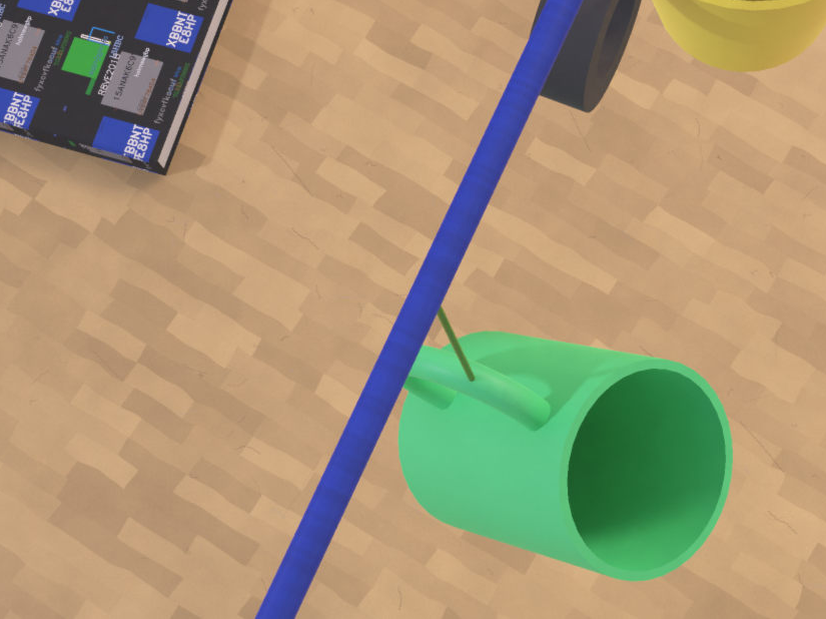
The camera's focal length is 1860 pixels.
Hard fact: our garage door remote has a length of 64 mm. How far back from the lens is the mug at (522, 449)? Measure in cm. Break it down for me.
Real size ≈ 11.0 cm
Edges: (399, 428), (729, 484)
Size in the image = √((729 − 399)² + (484 − 428)²) = 335 px
Depth = focal length × real size ÷ size in the image = 1860 × 11.0 ÷ 335 = 61.1 cm
